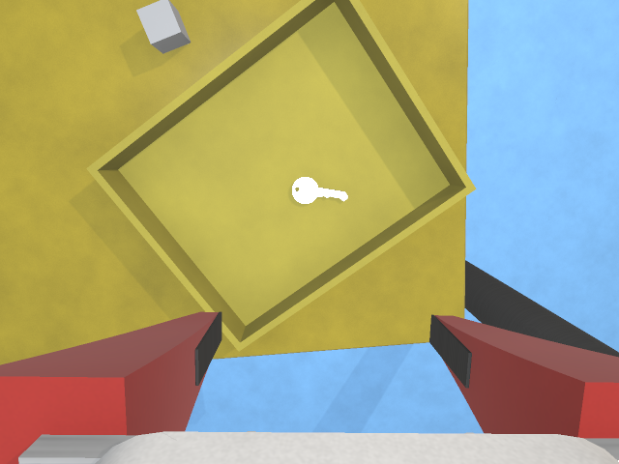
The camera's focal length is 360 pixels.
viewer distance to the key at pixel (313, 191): 0.32m
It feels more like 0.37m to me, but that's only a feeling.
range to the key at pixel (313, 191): 0.32m
